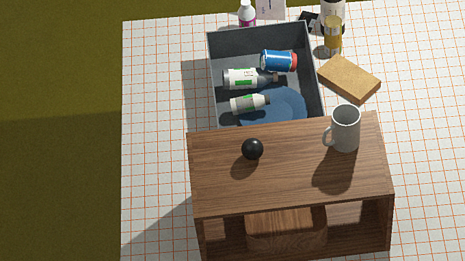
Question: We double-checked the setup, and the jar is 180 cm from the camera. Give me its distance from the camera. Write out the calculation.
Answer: Distance ≈ 180.0 cm (your figure)
There's nothing to calculate: the depth is 180.0 cm.
